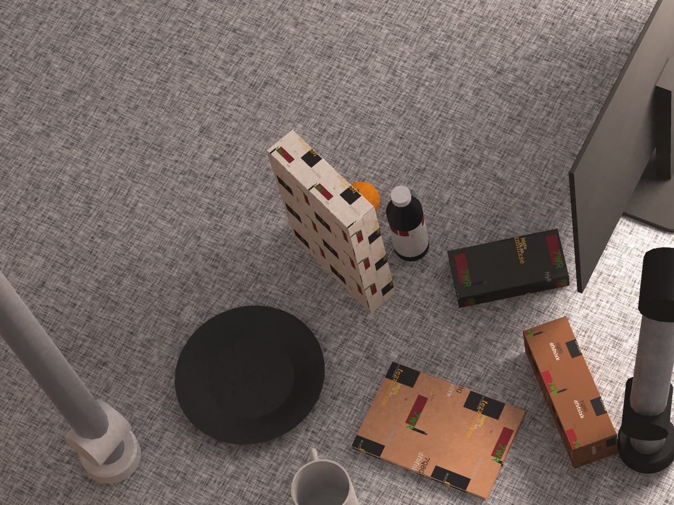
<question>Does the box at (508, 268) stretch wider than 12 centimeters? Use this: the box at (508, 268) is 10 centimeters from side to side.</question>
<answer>no</answer>
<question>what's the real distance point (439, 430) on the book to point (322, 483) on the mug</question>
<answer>21 centimeters</answer>
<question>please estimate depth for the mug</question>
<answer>355 centimeters</answer>
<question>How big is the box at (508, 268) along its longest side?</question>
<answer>19 centimeters</answer>
